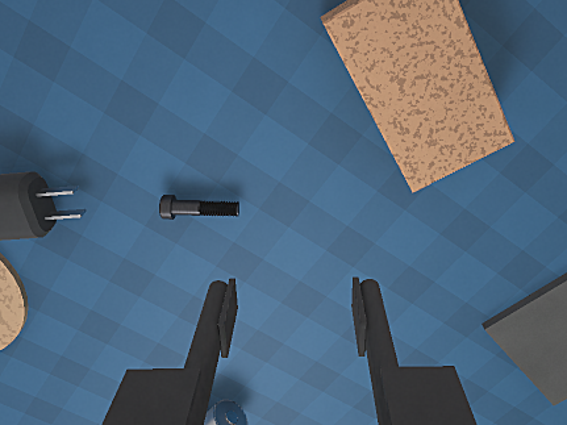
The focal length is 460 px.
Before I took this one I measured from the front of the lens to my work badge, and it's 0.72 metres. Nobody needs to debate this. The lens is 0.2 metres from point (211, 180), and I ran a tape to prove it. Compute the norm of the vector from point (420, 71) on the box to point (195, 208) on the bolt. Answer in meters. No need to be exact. 0.11 metres.
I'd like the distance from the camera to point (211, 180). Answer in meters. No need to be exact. 0.2 metres.
